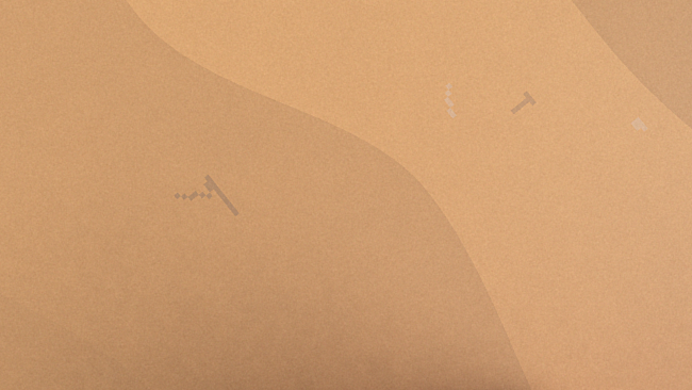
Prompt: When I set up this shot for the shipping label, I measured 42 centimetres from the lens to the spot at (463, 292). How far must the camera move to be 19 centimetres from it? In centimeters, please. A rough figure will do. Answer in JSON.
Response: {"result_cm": 23}

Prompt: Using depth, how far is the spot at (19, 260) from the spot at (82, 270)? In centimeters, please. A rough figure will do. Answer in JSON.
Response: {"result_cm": 1}

